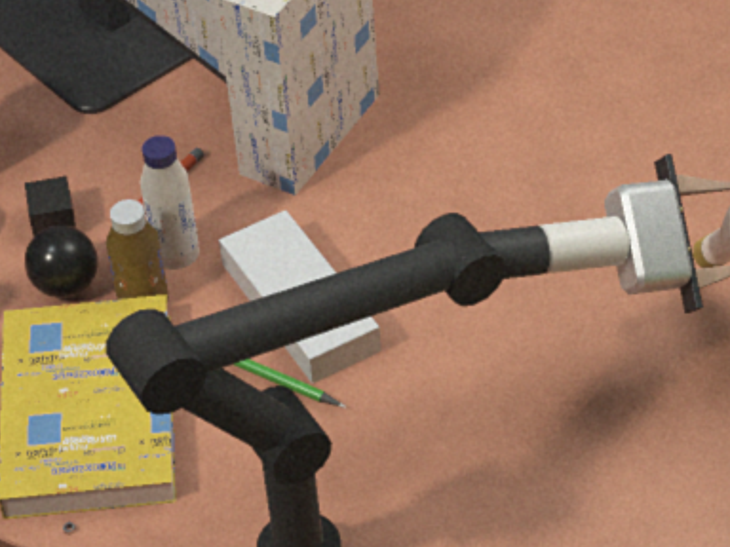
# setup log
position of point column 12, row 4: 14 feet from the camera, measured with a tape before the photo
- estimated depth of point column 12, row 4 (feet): 14
